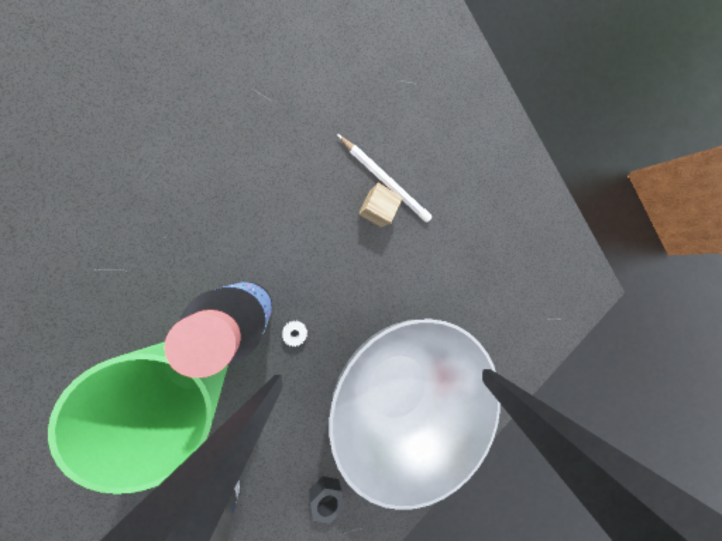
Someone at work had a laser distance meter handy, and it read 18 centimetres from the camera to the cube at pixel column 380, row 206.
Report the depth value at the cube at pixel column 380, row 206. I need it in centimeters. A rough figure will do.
18 centimetres
